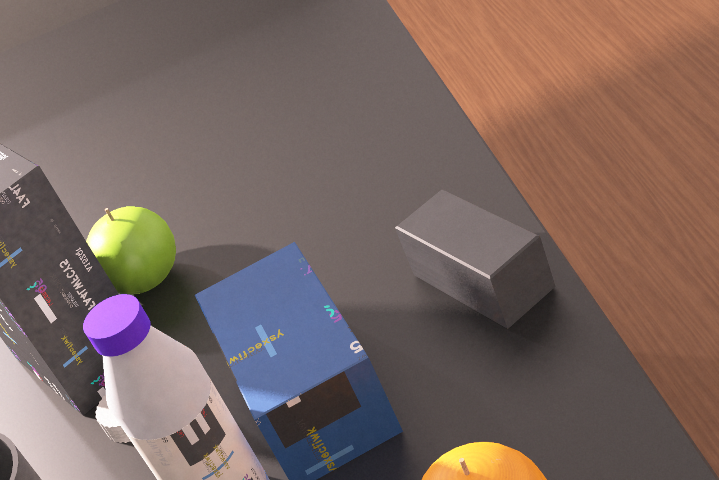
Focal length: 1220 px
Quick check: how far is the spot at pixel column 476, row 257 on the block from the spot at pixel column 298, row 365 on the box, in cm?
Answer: Approx. 12.8 cm.
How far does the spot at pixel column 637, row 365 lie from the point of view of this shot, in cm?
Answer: Approx. 67.7 cm.
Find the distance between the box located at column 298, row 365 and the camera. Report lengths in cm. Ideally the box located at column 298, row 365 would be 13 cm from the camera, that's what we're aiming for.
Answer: Approx. 66.9 cm.
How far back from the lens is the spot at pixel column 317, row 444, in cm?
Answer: Approx. 67.5 cm.
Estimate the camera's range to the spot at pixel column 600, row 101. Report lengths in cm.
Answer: Approx. 204 cm.
